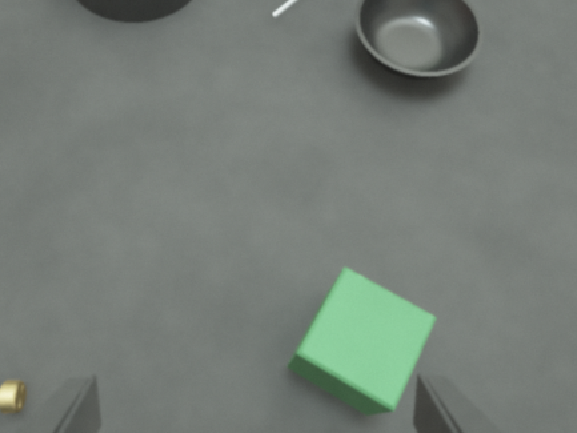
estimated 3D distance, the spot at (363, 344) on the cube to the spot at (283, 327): 5.8 centimeters
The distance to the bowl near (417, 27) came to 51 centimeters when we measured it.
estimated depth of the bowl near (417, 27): 51 centimeters
